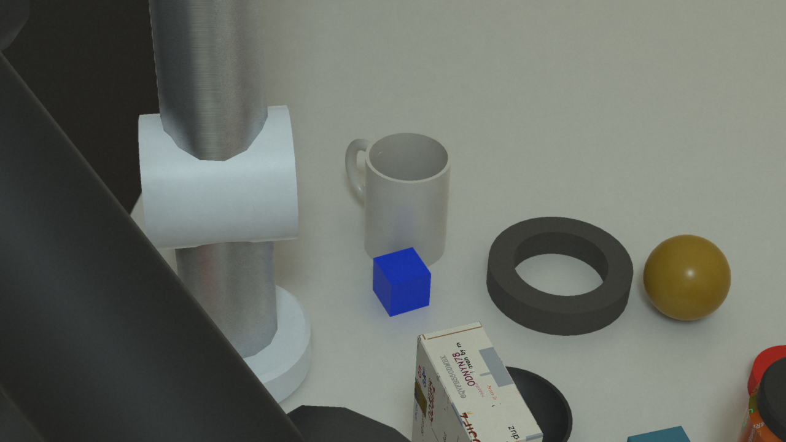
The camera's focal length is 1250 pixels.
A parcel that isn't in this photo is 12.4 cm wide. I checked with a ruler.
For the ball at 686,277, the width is 6.5 cm.
